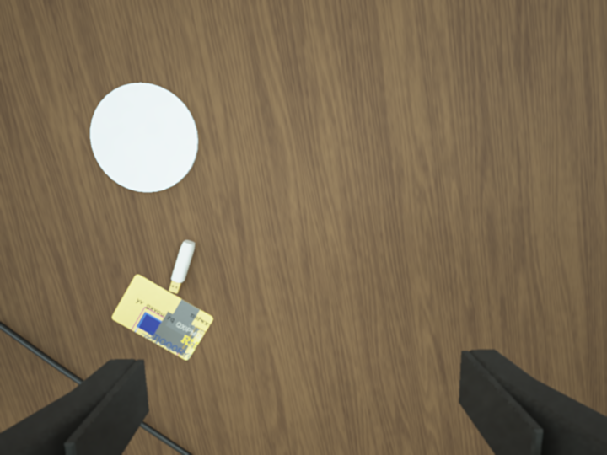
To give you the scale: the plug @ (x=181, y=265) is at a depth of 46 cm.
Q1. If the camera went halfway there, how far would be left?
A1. 23 cm

